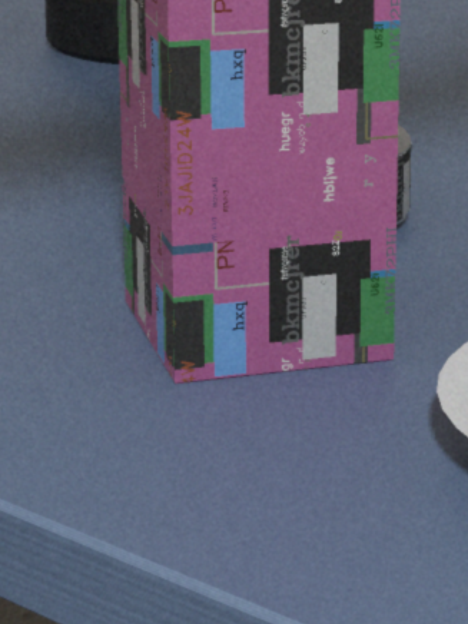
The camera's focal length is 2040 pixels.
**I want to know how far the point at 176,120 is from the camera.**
about 59 cm

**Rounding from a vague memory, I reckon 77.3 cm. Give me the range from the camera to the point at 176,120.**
about 59 cm

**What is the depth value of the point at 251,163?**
about 60.1 cm

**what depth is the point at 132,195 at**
about 65.6 cm

